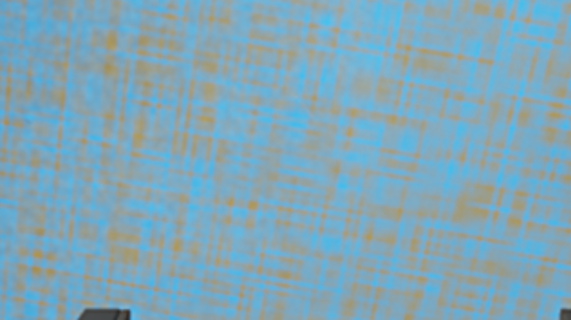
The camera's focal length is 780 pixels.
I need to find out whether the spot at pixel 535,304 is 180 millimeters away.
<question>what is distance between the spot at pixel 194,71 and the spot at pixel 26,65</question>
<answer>Roughly 38 millimeters</answer>
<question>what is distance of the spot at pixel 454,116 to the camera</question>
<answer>Roughly 172 millimeters</answer>
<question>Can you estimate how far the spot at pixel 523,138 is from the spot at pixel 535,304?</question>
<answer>Roughly 41 millimeters</answer>
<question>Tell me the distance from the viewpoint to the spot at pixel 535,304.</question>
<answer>Roughly 186 millimeters</answer>
